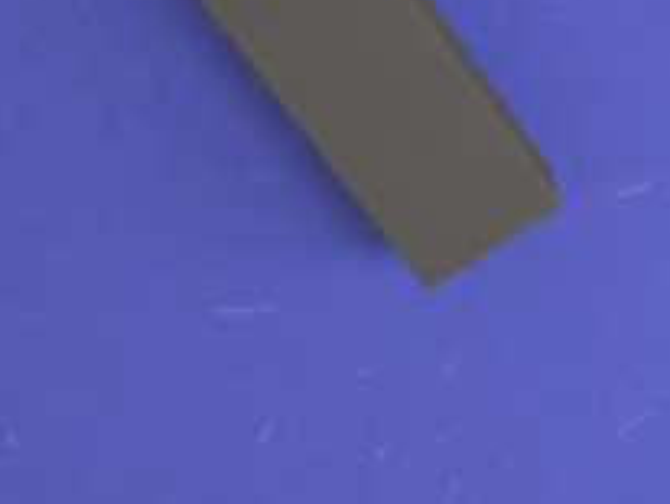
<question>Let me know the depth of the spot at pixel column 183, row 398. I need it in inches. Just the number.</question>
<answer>17.3</answer>
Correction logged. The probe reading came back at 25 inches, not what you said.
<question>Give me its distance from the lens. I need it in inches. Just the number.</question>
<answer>25</answer>
